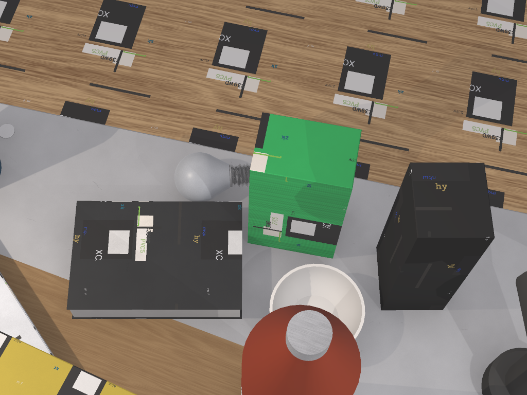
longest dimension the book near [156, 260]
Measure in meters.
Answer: That's around 0.174 metres.
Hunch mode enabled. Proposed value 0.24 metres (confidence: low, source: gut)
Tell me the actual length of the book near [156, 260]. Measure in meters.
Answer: Probably 0.174 metres.
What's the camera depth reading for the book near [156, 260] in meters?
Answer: Close to 0.87 metres.
